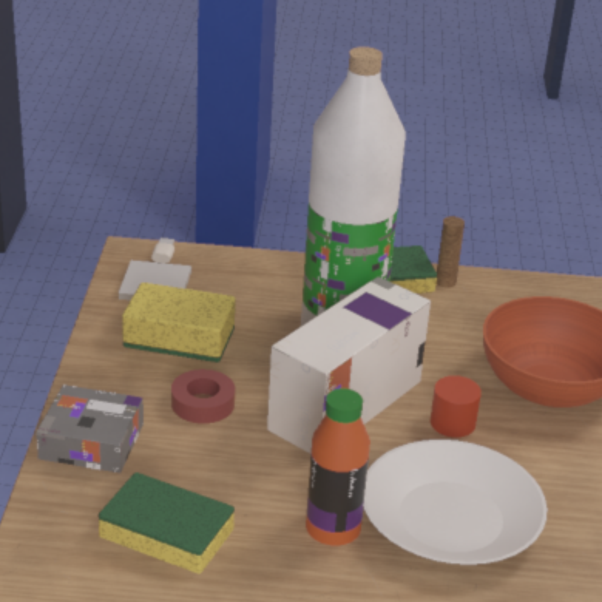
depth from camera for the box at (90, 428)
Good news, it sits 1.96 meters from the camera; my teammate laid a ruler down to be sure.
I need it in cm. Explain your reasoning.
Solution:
Depth: about 196.0 cm (given)
So the depth is 196.0 cm.
